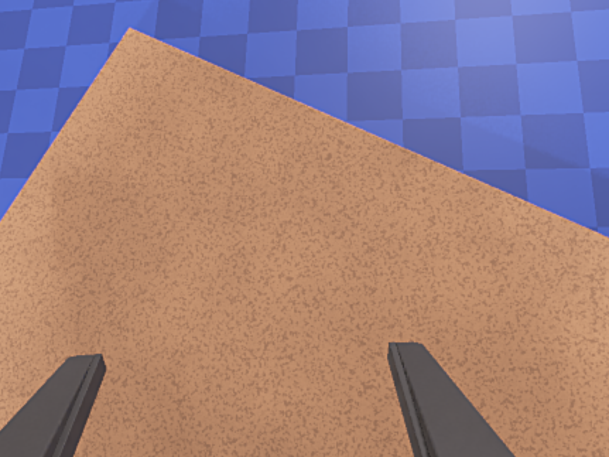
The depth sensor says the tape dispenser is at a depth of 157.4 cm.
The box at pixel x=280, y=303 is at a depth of 16.2 cm.
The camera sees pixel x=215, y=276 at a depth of 16.7 cm.
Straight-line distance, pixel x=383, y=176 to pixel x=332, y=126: 2.7 cm.
